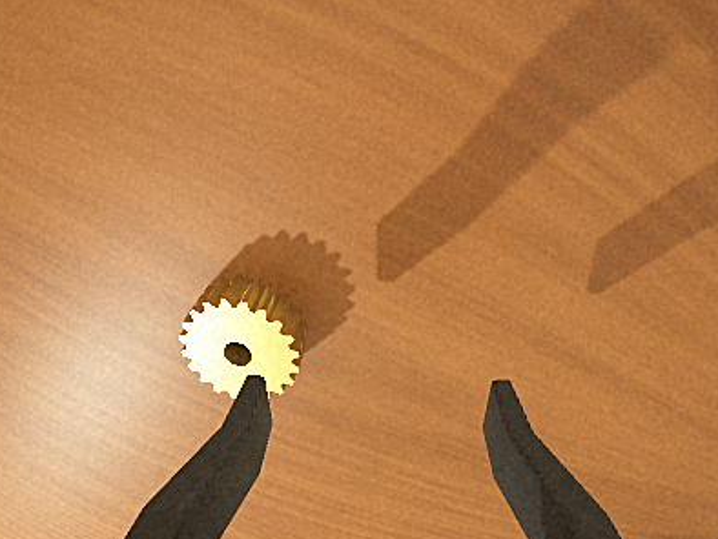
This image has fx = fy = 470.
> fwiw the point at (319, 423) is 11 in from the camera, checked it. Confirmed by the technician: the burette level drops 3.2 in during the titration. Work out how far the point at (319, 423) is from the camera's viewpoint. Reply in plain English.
In camera coordinates, the point at (319, 423) has a depth of 11 in.
